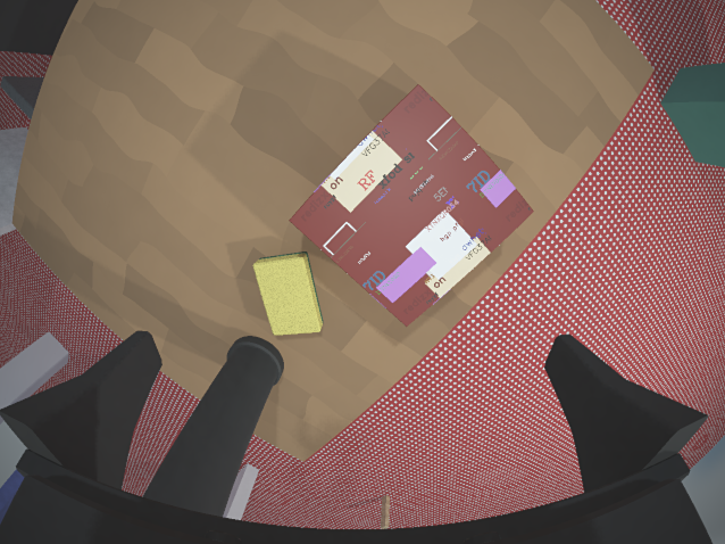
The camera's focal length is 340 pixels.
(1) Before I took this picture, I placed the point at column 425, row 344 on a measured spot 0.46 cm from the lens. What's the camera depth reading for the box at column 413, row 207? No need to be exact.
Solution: 0.32 metres
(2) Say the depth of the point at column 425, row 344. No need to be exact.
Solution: That 0.46 cm doesn't fit this picture. I'd estimate 0.46 metres.
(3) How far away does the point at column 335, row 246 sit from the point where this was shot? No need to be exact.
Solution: 0.33 metres
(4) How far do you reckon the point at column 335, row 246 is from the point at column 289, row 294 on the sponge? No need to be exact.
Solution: 0.12 metres
